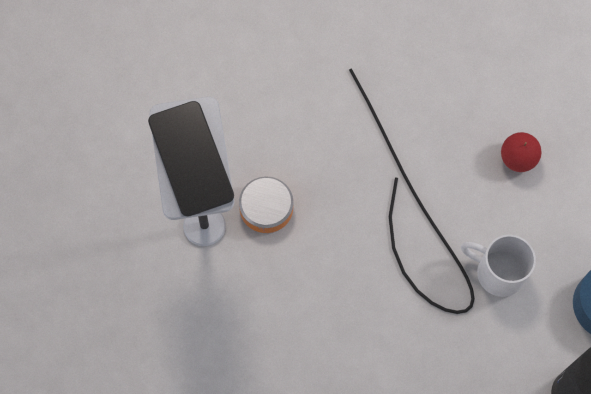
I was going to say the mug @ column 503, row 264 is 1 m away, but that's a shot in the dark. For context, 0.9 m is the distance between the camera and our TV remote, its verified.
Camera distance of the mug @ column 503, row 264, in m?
The distance between the lens and the mug @ column 503, row 264 is 1.9 m.

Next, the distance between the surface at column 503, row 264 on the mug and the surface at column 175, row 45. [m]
The direct distance between the surface at column 503, row 264 on the mug and the surface at column 175, row 45 works out to 0.6 m.

